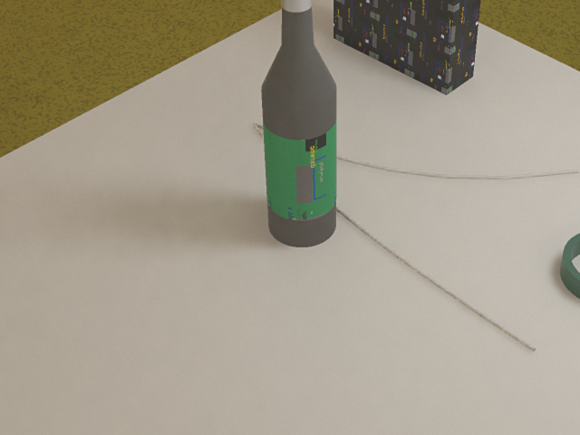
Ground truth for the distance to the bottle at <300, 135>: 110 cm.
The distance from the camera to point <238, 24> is 322.9 cm.
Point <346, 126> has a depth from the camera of 135.7 cm.
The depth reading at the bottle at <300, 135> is 110 cm.
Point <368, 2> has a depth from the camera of 141.2 cm.
